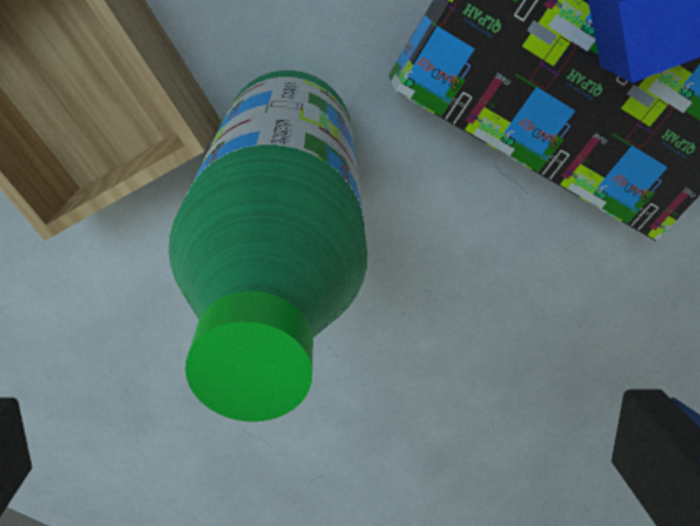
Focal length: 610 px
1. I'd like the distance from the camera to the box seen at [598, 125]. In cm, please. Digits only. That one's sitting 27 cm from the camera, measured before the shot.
27
